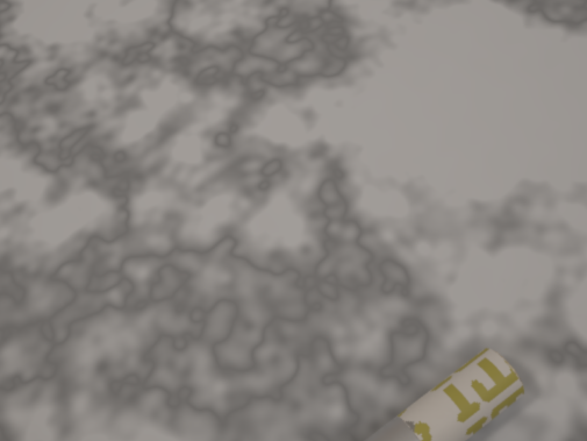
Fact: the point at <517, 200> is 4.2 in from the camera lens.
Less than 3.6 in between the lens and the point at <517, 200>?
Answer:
no
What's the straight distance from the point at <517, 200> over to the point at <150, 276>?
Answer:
2.3 in
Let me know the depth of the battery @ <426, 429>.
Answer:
3.4 in
